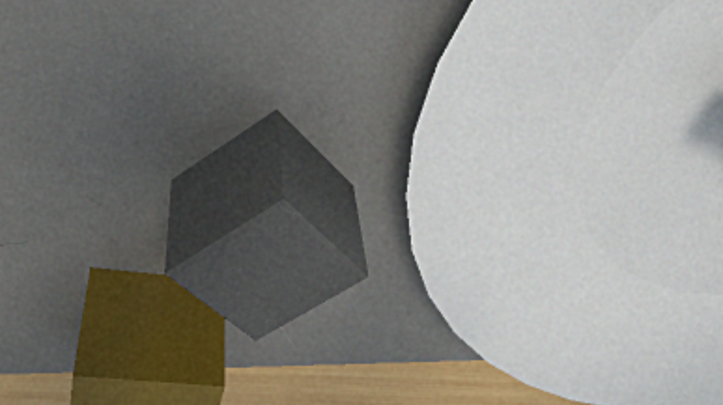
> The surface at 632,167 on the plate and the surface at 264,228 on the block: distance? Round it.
12 centimeters or so.
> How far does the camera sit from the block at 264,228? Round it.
Depth: 22 centimeters.
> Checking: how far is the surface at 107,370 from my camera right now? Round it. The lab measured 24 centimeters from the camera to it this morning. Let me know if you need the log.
Depth: 24 centimeters.
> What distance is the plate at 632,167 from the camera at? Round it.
The camera is 26 centimeters from the plate at 632,167.
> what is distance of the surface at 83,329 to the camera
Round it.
It's 25 centimeters away.
